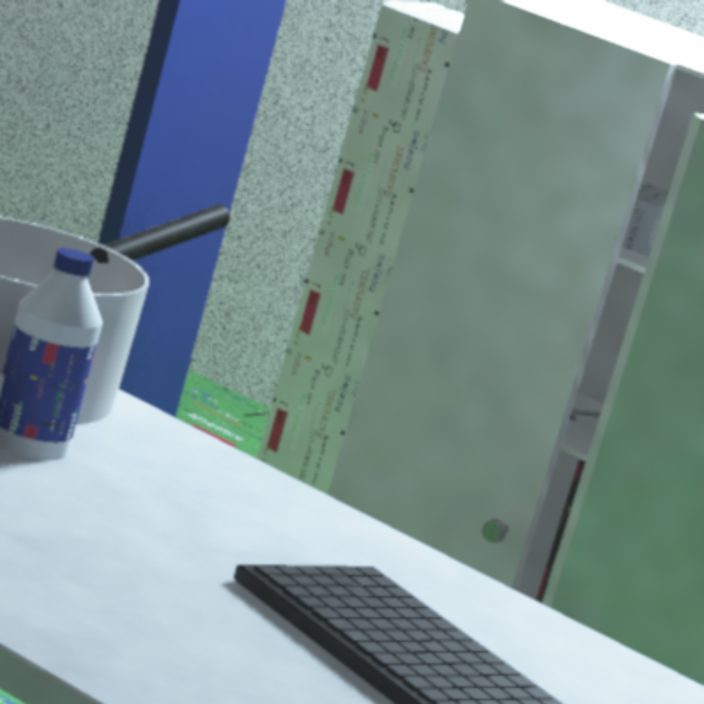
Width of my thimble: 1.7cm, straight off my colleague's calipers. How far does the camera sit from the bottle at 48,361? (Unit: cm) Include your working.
Actual size ≈ 6.7 cm
Endpoints: (9, 342), (91, 363)
Size in pixels = sqrt((91 - 9)^2 + (363 - 342)^2) = 85 px
Focal length ≈ 3240 px
Depth = focal length * actual size / size in pixels = 3240 * 6.7 / 85 = 255.4 cm
